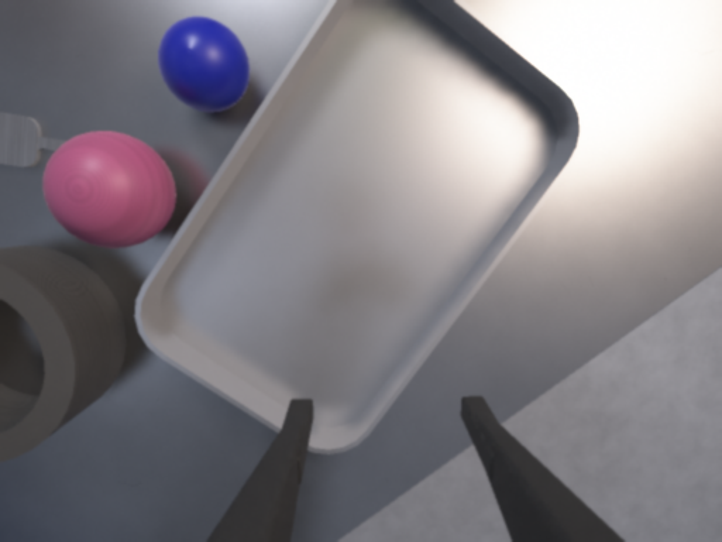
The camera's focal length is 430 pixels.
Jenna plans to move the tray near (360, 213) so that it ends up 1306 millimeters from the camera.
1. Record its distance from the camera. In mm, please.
approximately 245 millimeters
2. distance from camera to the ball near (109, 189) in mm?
approximately 190 millimeters
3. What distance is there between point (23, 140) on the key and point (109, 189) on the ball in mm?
approximately 92 millimeters
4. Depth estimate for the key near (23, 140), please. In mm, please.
approximately 234 millimeters
